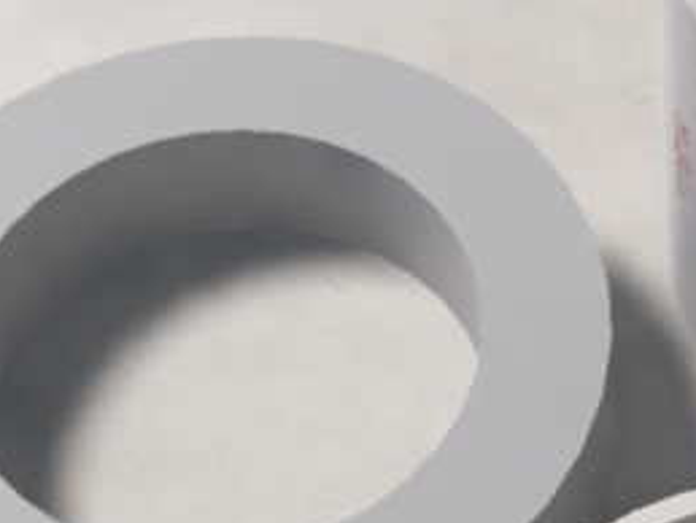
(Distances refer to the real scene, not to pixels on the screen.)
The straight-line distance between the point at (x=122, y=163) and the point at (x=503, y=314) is 66mm.
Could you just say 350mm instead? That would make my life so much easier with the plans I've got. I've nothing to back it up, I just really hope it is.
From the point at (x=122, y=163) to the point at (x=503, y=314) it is 66mm.
